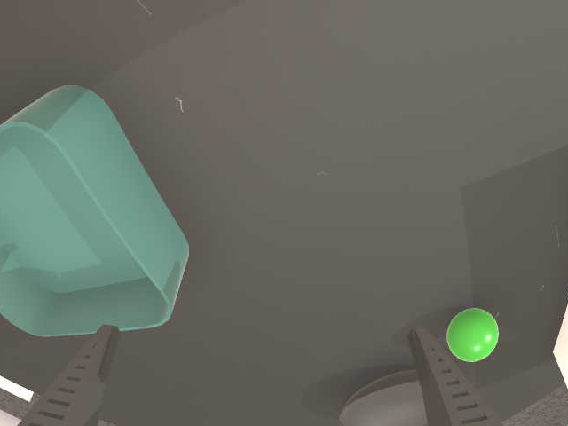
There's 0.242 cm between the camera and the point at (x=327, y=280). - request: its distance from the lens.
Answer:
Roughly 0.242 metres. The 0.242 cm figure must have the wrong number or unit.
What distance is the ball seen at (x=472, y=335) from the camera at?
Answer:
Estimated at 0.233 metres.
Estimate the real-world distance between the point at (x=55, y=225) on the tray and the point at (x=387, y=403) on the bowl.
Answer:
That's roughly 0.372 metres.
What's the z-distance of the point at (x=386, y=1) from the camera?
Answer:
It's about 0.137 metres away.
